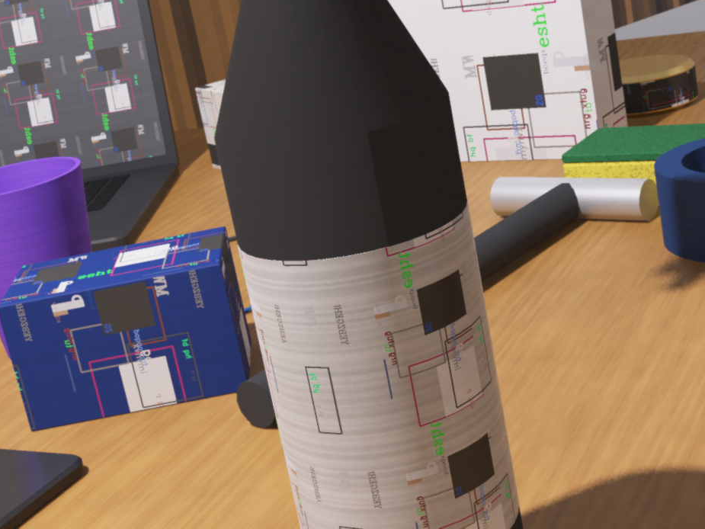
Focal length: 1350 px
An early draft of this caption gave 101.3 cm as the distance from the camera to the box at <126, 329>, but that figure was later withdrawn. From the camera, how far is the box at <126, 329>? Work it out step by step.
Physical span ≈ 13.0 cm
Opposite edges: (9, 352), (243, 306)
Apparent span = √((243 - 9)² + (352 - 306)²) = 238 px
Distance from the camera = focal length · physical span / apparent span = 1350 · 13.0 / 238 = 73.7 cm
